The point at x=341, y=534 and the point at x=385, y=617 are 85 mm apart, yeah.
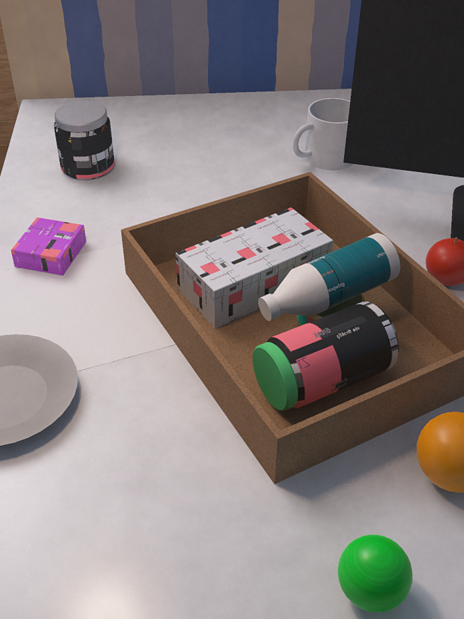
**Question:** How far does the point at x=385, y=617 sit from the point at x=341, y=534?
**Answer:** 85 mm

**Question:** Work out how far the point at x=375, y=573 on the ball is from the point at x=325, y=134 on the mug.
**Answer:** 714 mm

